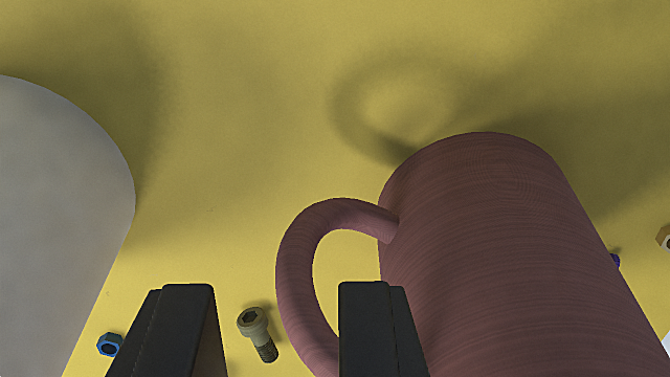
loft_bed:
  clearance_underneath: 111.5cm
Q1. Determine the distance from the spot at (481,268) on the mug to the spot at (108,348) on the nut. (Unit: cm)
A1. ~18.3cm

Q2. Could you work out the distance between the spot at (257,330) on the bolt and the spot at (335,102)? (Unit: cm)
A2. Roughly 10.2cm in a straight line.

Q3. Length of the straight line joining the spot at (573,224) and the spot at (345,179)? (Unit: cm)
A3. Close to 8cm.

